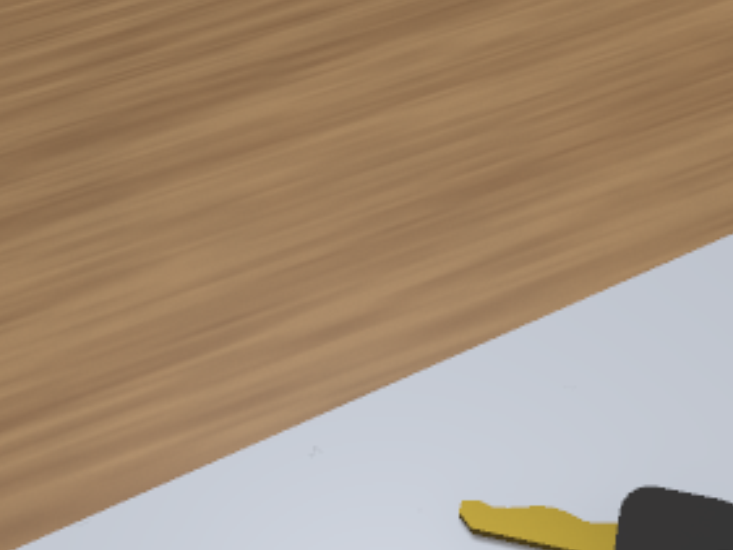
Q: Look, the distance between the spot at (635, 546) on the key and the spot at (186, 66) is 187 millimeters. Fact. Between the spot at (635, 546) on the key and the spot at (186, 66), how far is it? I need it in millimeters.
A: 187 millimeters
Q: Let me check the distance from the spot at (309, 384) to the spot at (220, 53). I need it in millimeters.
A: 123 millimeters
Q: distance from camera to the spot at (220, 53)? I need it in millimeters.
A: 302 millimeters
